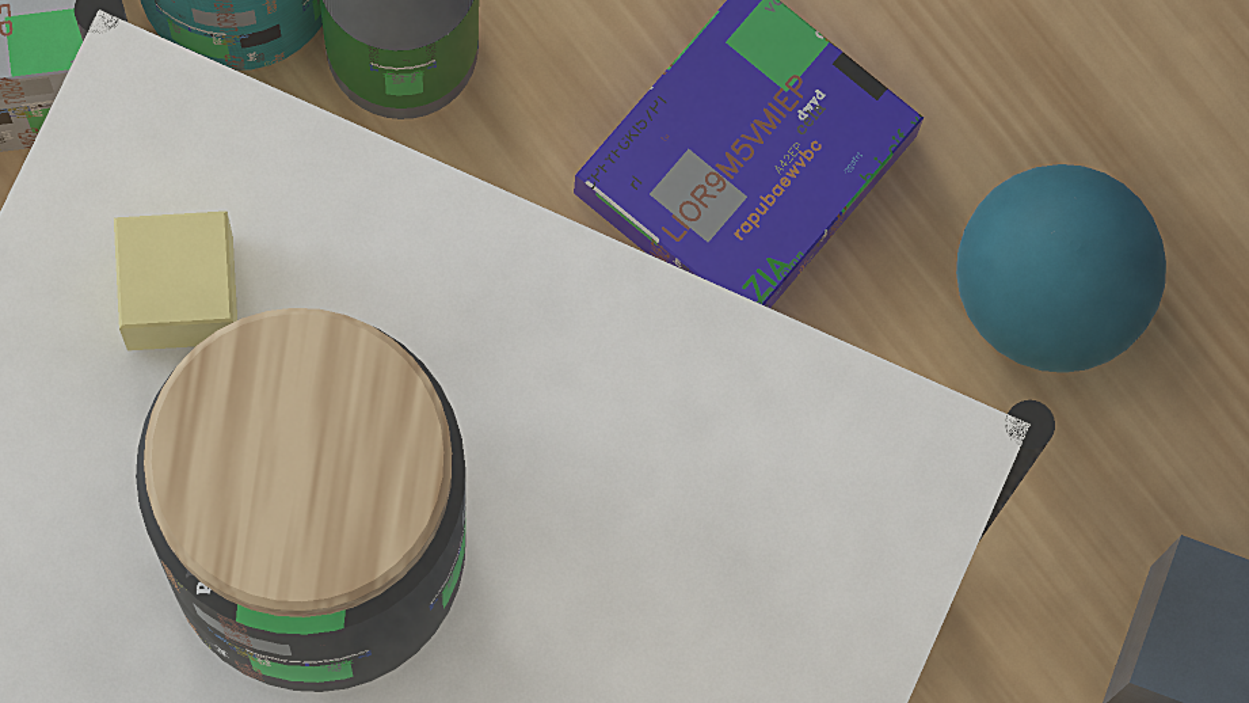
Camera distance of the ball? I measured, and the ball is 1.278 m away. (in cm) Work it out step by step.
Depth = 127.8 cm, as given
Answer: 127.8 cm
